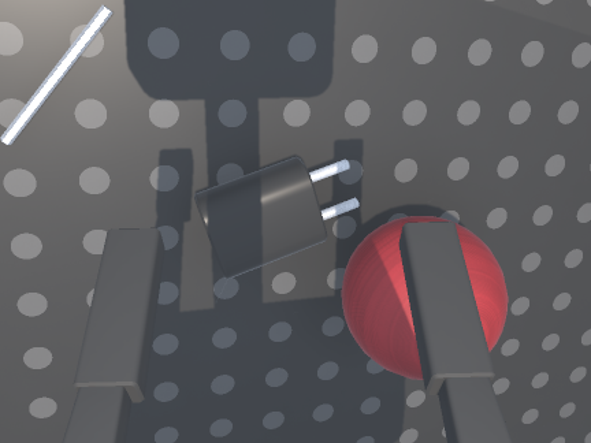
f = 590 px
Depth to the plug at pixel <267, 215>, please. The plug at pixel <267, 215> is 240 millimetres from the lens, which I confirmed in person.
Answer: 240 millimetres.
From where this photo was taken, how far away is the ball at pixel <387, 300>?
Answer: About 235 millimetres.
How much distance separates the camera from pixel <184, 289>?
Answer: About 271 millimetres.
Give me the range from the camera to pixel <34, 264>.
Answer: About 246 millimetres.
